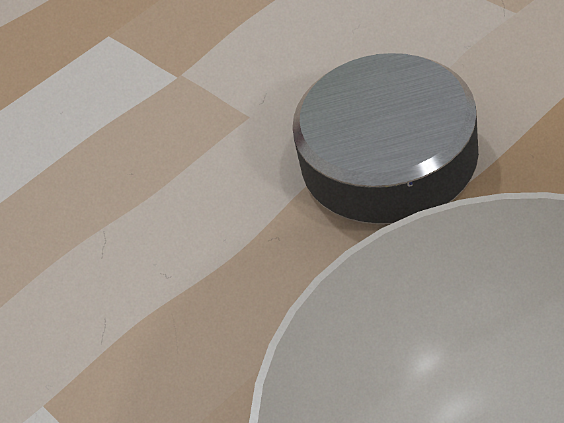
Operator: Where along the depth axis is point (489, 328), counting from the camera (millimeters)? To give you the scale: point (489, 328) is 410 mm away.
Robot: 410
